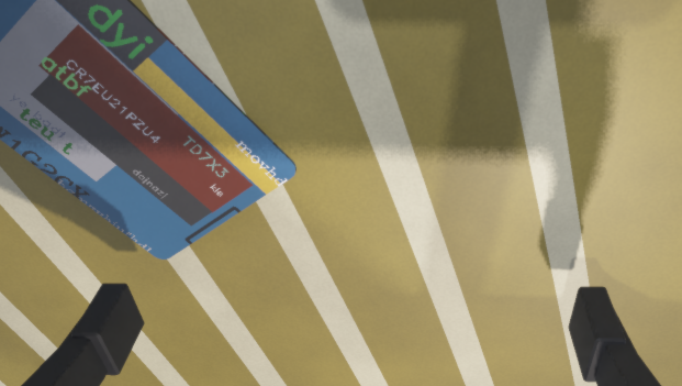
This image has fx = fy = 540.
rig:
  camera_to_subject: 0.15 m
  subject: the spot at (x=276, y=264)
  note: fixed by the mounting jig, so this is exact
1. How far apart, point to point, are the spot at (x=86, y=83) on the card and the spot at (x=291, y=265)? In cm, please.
6.6
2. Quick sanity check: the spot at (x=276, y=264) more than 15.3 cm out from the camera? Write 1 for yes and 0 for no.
0
